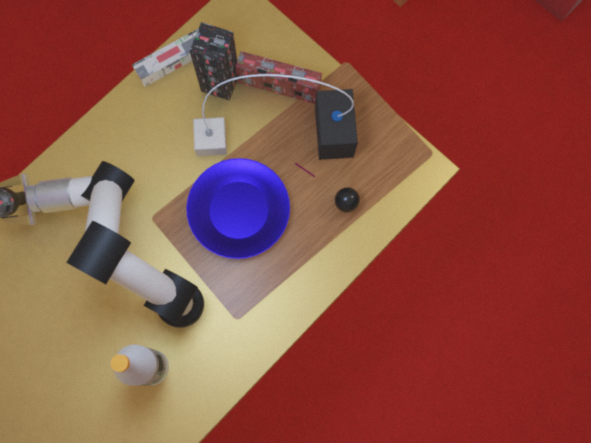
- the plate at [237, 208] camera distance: 159cm
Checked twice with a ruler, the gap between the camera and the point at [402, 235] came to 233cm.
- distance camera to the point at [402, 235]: 233cm
